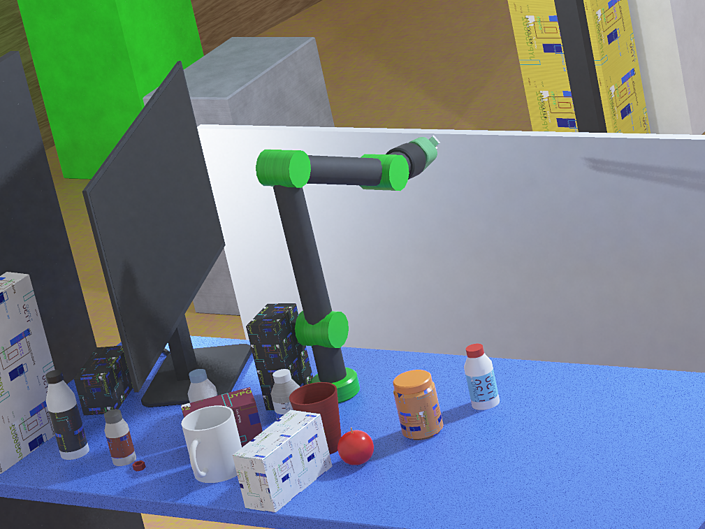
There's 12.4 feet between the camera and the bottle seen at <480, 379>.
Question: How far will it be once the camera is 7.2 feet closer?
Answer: 5.2 feet

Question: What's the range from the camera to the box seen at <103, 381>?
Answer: 13.2 feet

